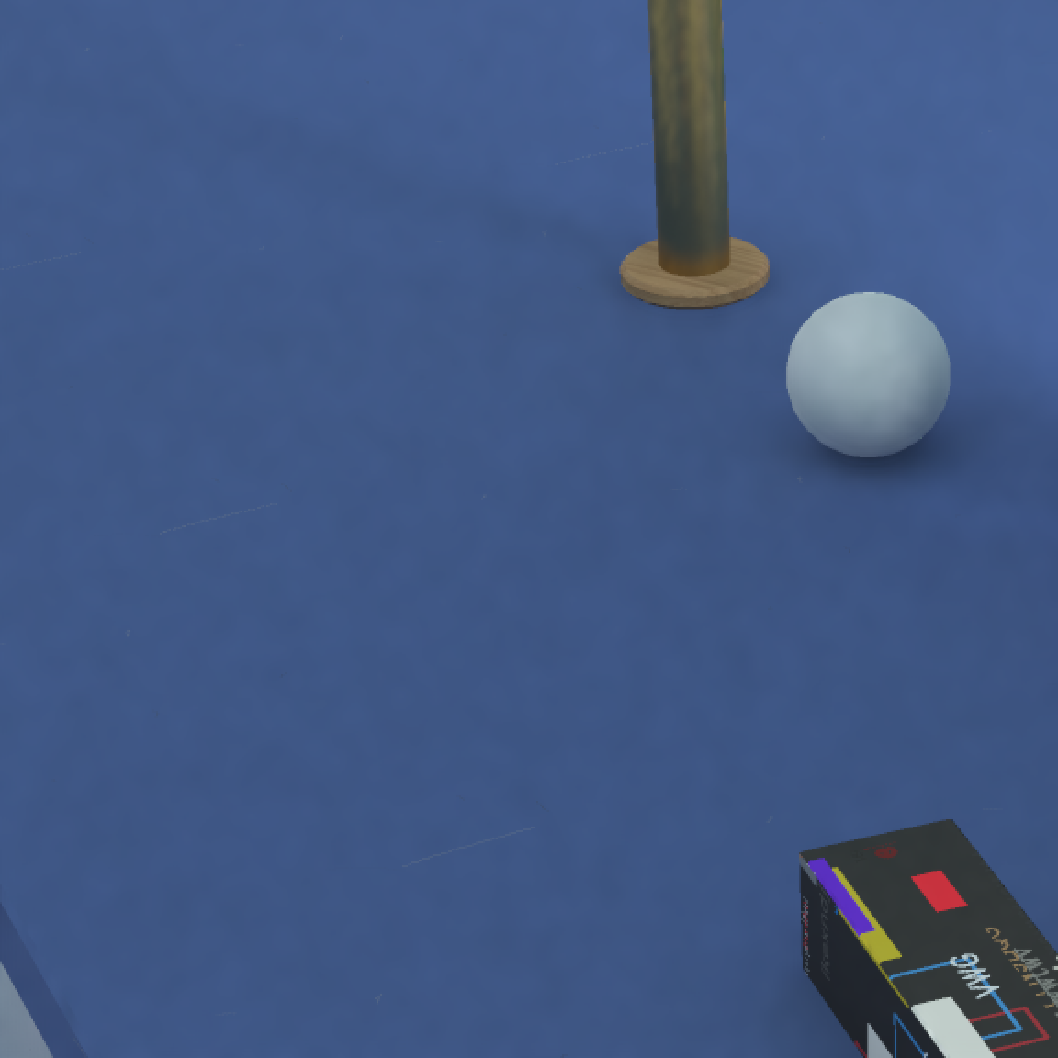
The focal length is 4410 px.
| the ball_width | 0.06 m |
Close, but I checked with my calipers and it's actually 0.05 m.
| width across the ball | 0.05 m |
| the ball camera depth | 1.34 m |
